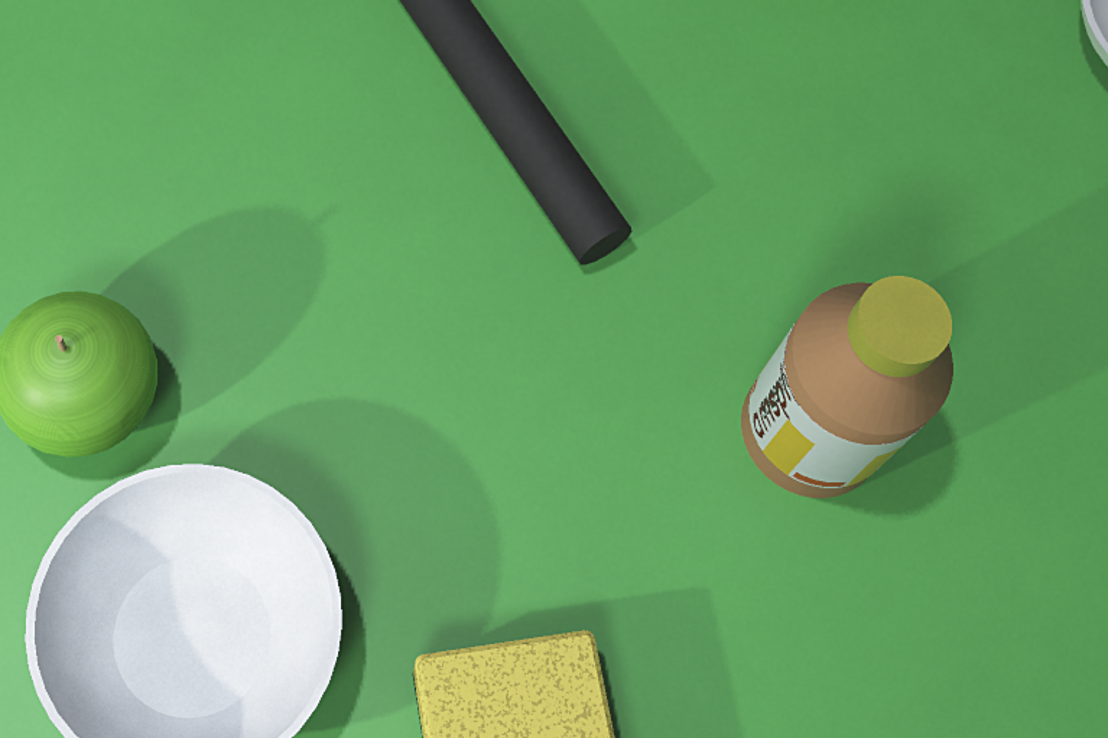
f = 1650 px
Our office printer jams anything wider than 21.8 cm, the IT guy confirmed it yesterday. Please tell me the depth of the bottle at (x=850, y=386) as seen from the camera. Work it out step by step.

True size ≈ 5.2 cm
Opposite edges: (793, 326), (907, 439)
Size in the image = √((907 - 793)² + (439 - 326)²) = 161 px
Depth = focal length · true size / size in the image = 1650 · 5.2 / 161 = 53.3 cm
